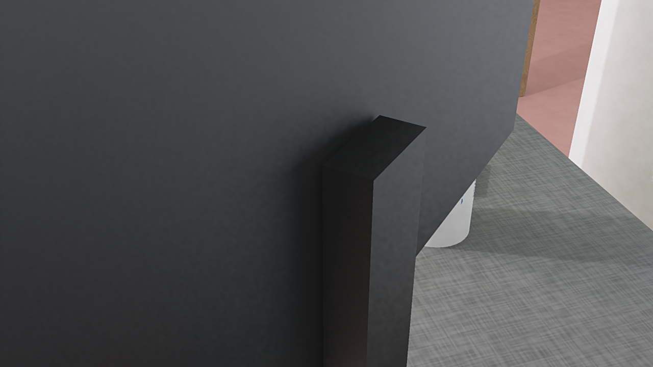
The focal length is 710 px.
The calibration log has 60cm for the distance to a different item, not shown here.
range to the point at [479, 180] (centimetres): 82
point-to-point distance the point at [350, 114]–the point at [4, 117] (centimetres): 18
